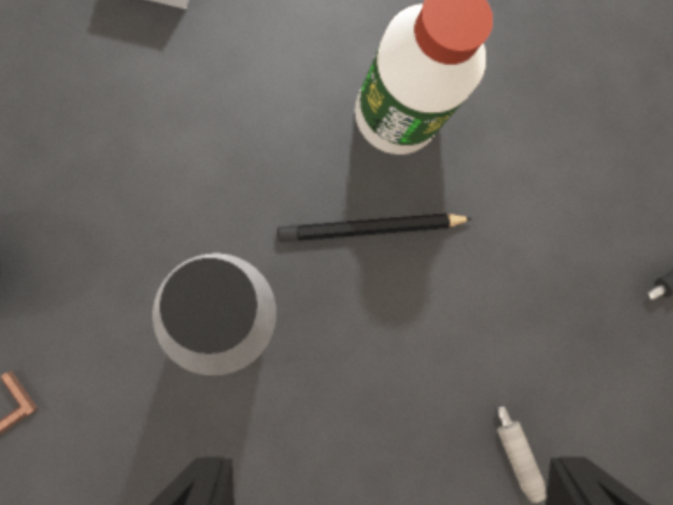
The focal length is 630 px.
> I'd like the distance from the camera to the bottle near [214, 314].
19.5 cm.
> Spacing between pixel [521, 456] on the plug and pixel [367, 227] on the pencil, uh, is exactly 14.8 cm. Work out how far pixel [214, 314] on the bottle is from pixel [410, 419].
17.7 cm.
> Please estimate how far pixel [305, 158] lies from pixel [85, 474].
20.2 cm.
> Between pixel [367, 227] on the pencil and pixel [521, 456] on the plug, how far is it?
14.8 cm.
